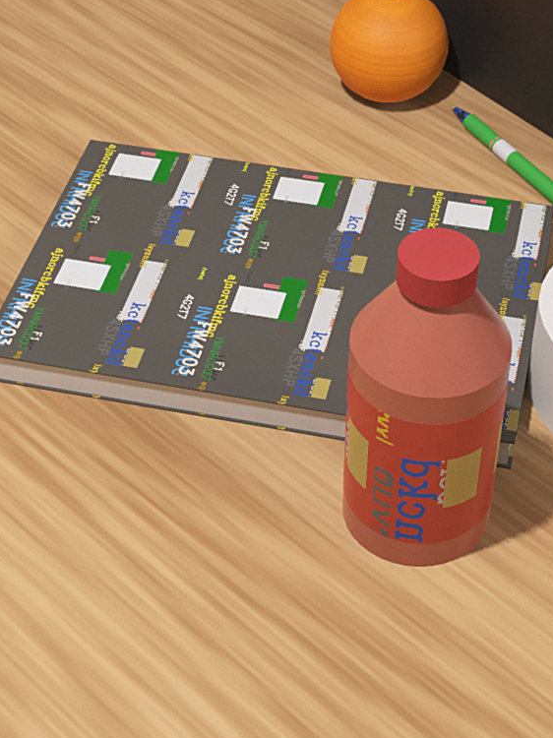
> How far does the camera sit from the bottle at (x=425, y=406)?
23.8 inches
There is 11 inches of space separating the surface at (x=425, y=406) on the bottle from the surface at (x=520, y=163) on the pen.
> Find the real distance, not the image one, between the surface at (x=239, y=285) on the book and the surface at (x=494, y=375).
7.5 inches
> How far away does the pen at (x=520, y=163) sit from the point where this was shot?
32.7 inches
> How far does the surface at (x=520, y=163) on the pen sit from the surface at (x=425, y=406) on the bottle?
11 inches
